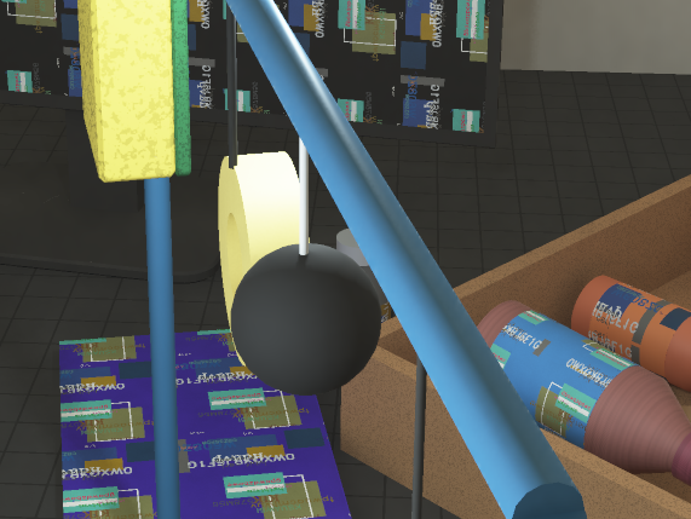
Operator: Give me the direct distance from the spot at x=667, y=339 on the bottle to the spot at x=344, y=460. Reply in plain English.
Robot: About 22 cm, straight-line.
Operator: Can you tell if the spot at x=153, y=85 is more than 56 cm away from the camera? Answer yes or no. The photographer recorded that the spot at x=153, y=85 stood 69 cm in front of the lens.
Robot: yes
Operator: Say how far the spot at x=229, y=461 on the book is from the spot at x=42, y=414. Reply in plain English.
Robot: It comes to 16 cm.
